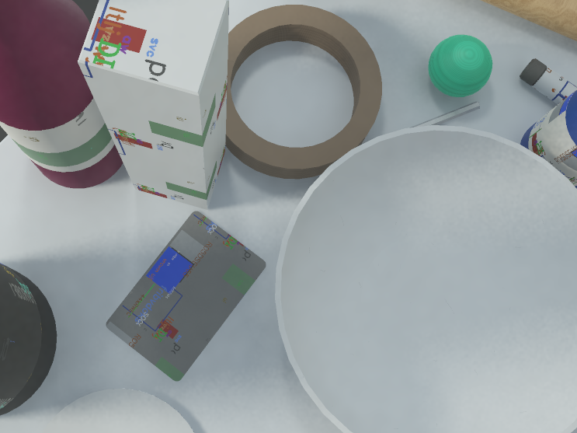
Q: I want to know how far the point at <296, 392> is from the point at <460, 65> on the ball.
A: 20.9cm
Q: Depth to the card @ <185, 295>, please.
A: 45.8cm
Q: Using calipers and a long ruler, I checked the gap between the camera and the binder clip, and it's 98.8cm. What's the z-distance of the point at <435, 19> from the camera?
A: 50.6cm
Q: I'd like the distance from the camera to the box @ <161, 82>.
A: 27.6cm
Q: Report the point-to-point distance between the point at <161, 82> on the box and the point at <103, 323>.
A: 21.6cm
